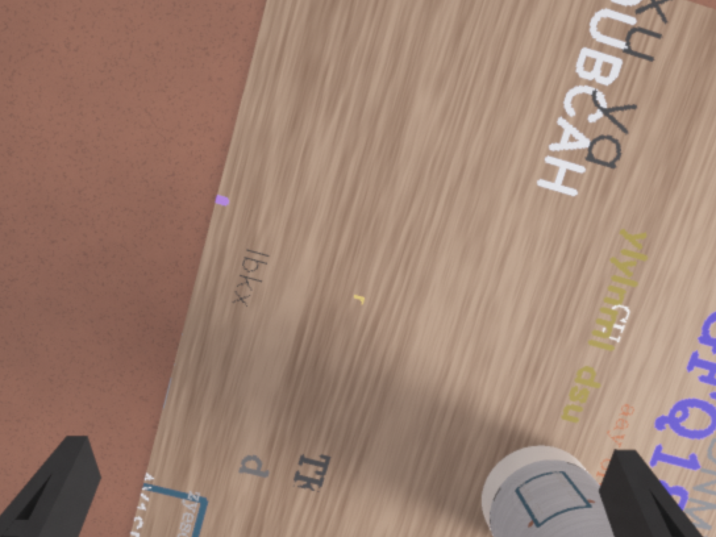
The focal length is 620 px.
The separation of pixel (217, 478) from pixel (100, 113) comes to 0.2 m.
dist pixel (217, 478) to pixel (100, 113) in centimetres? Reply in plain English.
Measured point to point, pixel (217, 478) and pixel (100, 113) are 20 cm apart.

